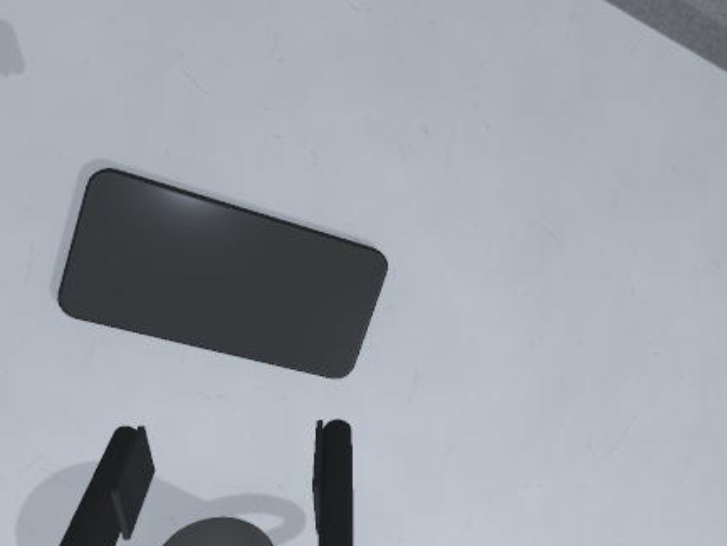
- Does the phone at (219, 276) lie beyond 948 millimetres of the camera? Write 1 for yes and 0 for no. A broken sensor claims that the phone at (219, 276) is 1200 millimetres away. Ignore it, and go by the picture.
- 0
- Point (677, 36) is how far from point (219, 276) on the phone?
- about 1038 millimetres
